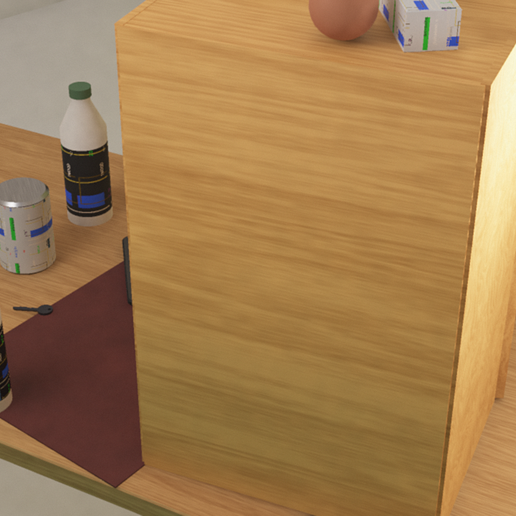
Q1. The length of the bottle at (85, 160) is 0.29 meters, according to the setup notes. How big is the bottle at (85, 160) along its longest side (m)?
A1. 0.29 meters

